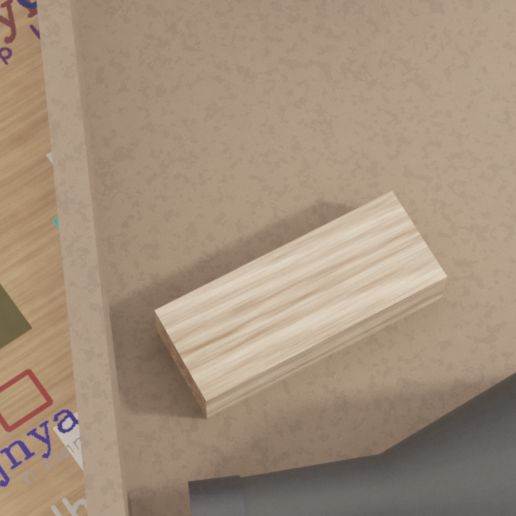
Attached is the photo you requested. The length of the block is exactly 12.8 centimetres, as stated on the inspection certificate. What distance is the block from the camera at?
85.2 centimetres
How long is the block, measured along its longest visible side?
12.8 centimetres
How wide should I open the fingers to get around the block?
5.5 centimetres
